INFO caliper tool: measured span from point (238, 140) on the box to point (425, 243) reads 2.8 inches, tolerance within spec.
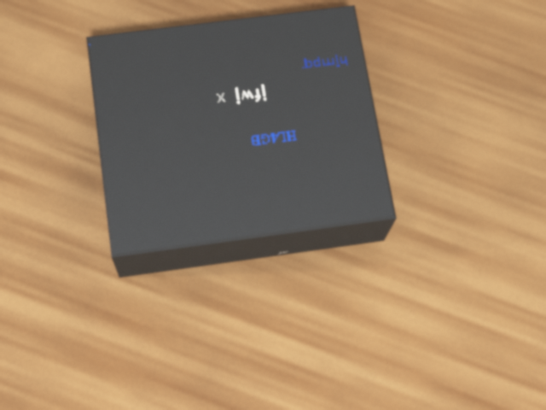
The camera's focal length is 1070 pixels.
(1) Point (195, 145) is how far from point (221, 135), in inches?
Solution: 0.3 inches.
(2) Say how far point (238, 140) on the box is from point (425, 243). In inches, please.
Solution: 2.8 inches.
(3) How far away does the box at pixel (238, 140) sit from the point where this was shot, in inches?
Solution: 12.8 inches.
